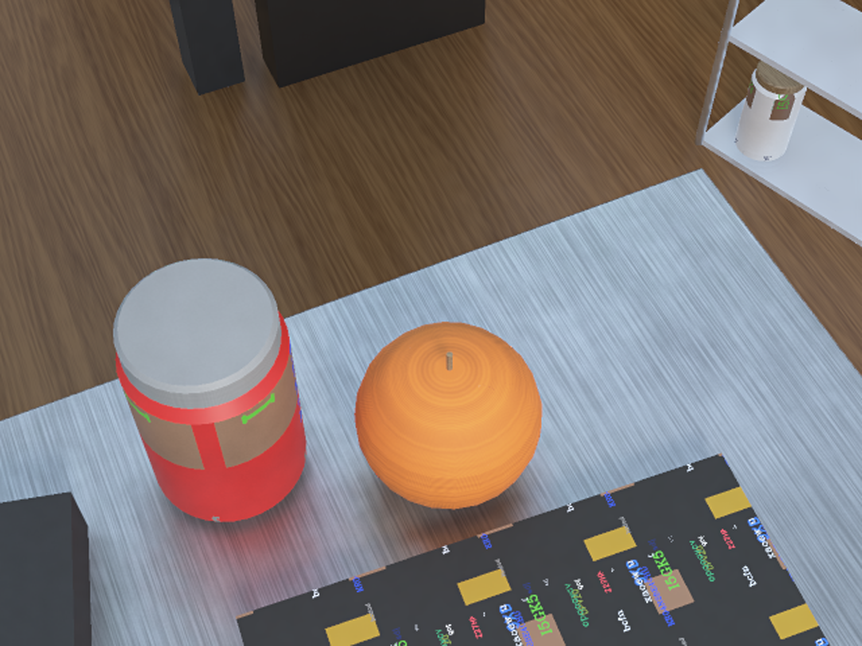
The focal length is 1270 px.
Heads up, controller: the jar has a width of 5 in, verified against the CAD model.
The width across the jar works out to 5 in.
